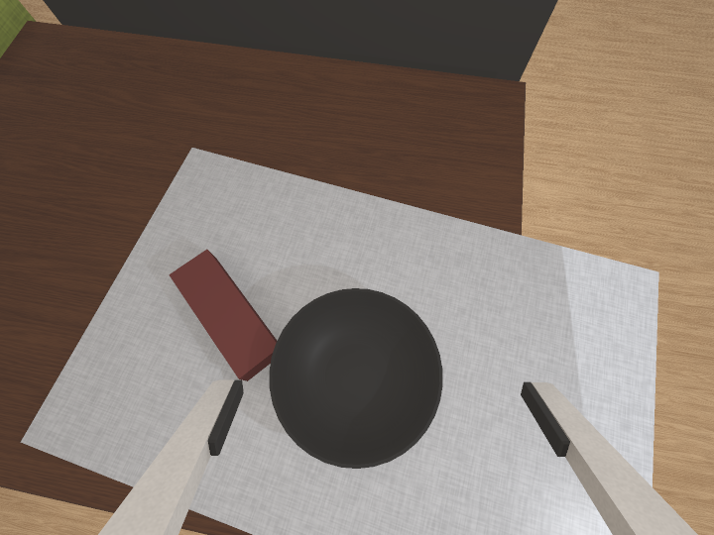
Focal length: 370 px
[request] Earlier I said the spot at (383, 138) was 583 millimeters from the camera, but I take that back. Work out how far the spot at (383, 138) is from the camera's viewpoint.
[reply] The spot at (383, 138) is at a depth of 500 millimeters.
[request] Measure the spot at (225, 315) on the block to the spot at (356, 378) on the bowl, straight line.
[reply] A straight line from the spot at (225, 315) on the block to the spot at (356, 378) on the bowl would be 150 millimeters long.
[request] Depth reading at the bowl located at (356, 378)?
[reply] The camera sees the bowl located at (356, 378) at a depth of 382 millimeters.
